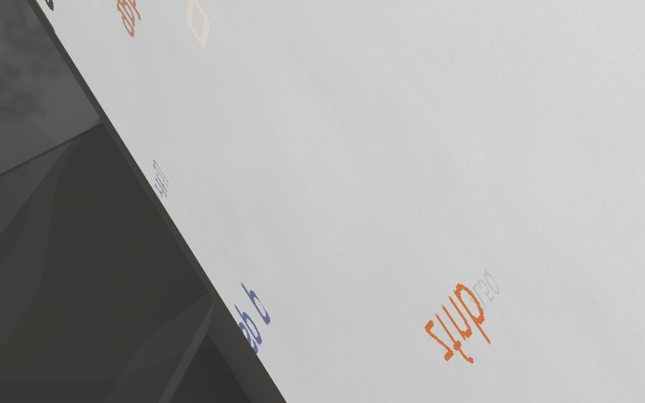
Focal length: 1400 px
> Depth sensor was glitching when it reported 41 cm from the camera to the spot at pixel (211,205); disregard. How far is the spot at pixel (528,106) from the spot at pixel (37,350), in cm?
30 cm.
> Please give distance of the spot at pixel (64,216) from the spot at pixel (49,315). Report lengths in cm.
3 cm.
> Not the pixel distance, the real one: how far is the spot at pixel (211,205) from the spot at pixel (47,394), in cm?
14 cm.
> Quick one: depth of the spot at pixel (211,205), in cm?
34 cm.
